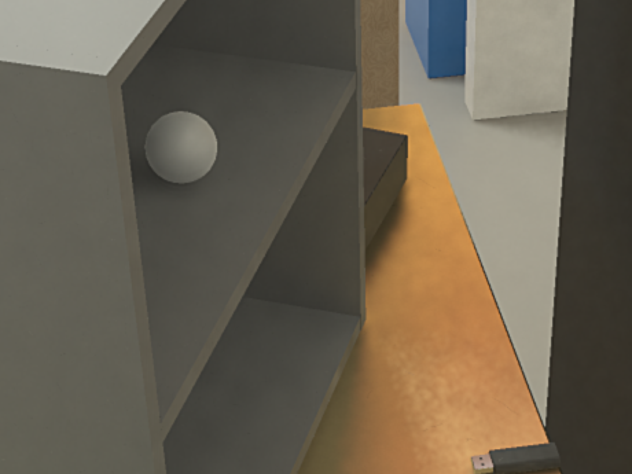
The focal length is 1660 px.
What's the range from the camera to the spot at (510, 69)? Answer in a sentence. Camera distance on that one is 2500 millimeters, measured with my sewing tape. The distance between the lens and the spot at (510, 69) is 2500 millimeters.
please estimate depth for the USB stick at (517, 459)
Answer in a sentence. Along the camera's viewing axis, the USB stick at (517, 459) is 1065 millimeters out.
